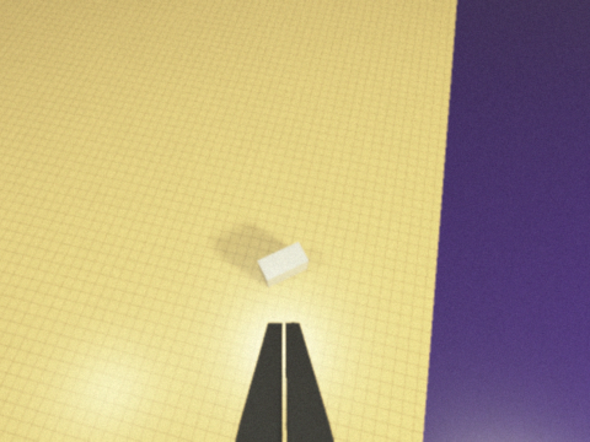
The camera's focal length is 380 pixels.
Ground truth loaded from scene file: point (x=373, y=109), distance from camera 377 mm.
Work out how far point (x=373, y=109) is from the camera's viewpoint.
377 mm
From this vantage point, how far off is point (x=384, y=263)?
312 mm
